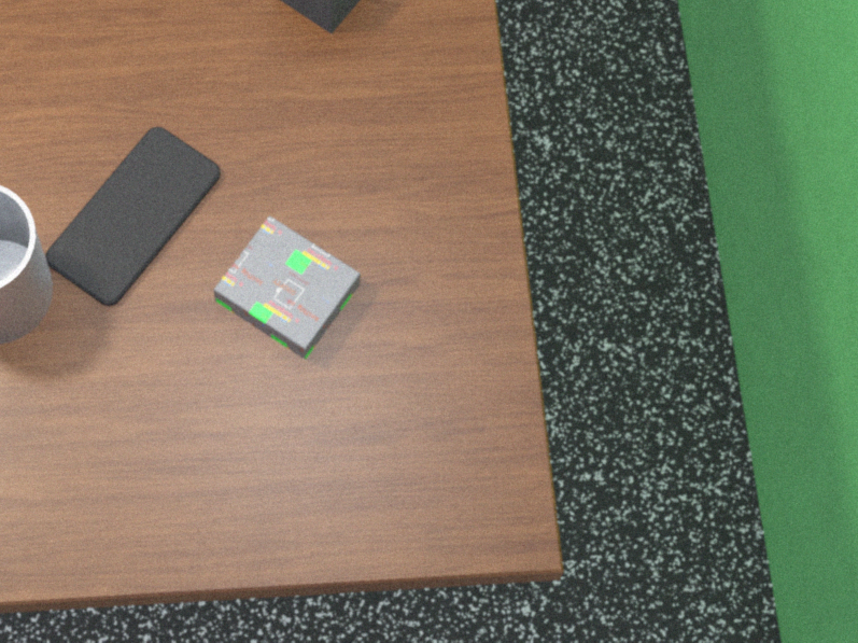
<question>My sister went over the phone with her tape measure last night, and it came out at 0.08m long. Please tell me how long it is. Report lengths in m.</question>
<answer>0.08 m</answer>
